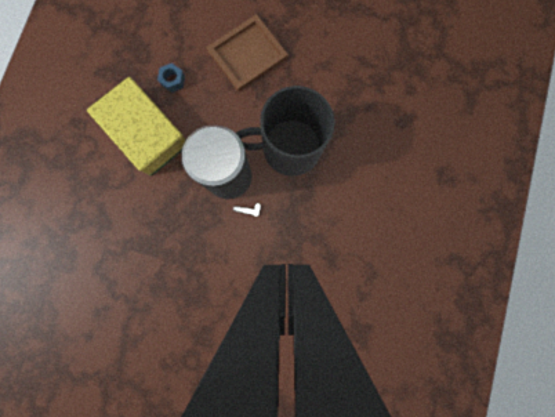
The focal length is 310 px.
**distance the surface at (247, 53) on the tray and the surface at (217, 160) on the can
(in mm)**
230mm.

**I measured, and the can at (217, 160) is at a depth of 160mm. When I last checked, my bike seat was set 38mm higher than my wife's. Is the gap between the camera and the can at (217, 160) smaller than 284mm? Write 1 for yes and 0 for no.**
1

